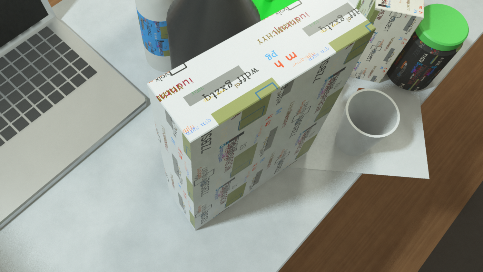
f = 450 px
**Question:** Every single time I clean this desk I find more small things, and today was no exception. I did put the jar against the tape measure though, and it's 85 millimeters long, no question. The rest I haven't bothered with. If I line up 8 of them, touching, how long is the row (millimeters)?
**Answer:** 680 millimeters

